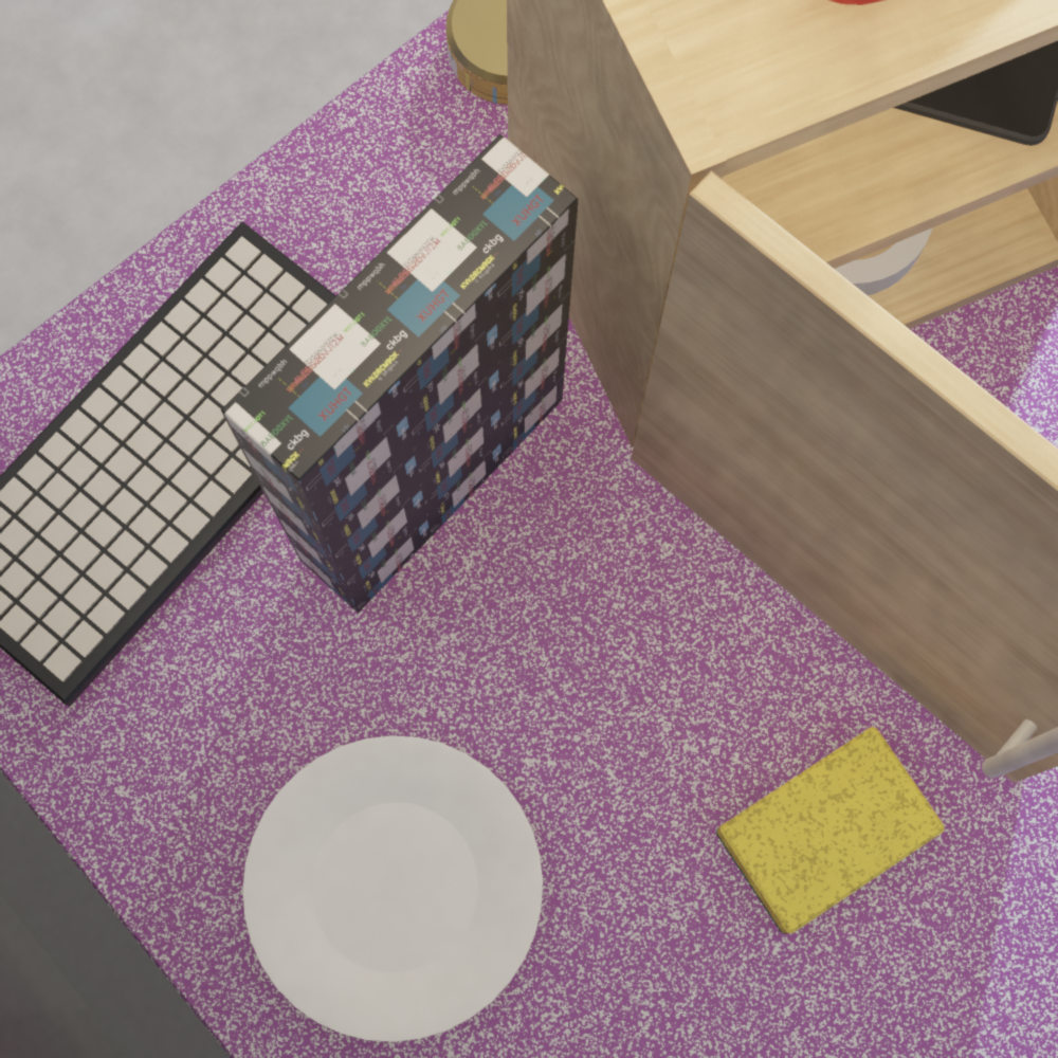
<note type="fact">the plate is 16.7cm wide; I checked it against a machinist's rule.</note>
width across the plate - 16.7cm
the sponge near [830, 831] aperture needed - 7cm
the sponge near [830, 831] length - 11cm
